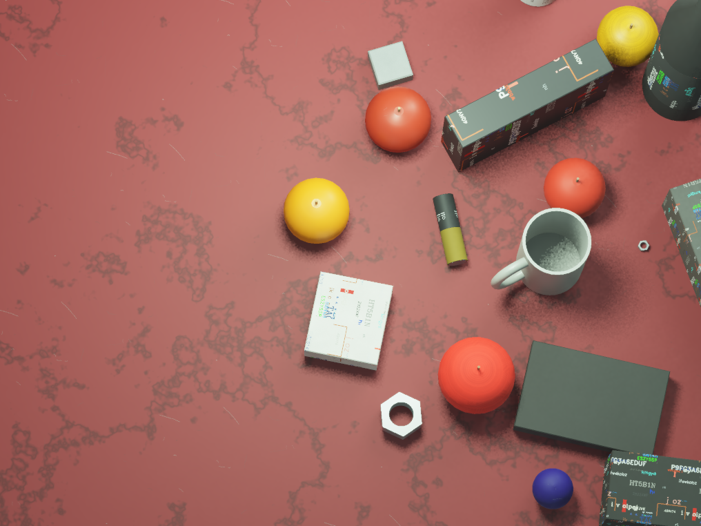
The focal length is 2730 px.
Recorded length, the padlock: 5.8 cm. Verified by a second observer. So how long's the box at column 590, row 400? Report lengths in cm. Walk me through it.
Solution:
Distance from the camera ≈ 267.6 cm
Opposite edges: (523, 385), (660, 416)
Apparent size = √((660 - 523)² + (416 - 385)²) = 140 px
Physical size = distance from the camera × apparent size / focal length = 267.6 × 140 / 2730 = 13.7 cm
